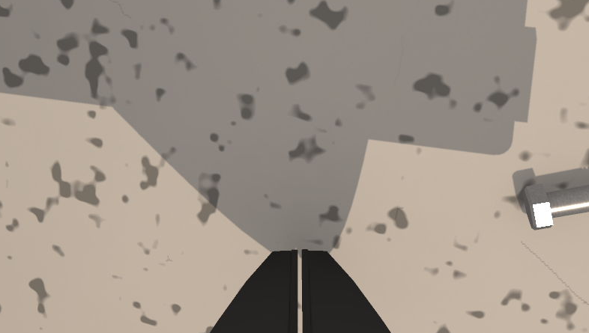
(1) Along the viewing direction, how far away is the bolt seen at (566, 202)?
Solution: 118 mm.
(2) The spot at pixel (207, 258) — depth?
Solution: 150 mm.
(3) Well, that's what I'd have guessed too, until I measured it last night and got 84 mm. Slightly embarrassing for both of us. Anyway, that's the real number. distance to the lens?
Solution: 84 mm.
